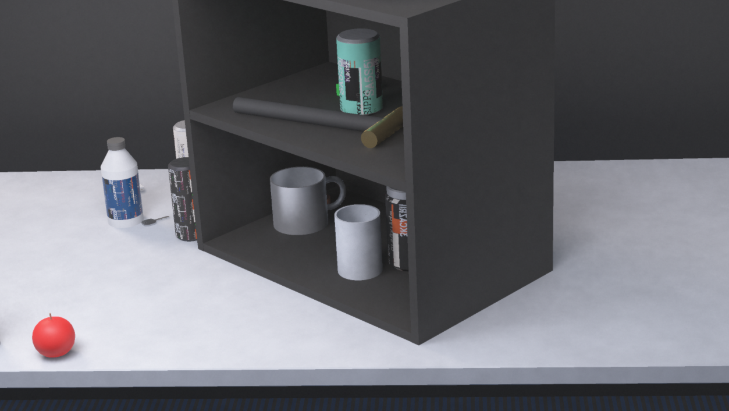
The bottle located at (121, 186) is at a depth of 2.36 meters.
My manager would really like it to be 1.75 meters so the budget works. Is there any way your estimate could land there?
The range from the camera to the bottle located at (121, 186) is 2.36 meters.
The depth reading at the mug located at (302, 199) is 2.27 meters.
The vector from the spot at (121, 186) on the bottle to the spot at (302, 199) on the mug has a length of 0.32 meters.
